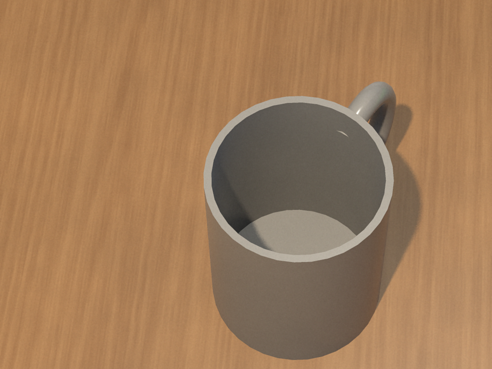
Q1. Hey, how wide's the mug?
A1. 7cm.

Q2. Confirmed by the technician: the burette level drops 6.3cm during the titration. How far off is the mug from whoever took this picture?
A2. 71cm.

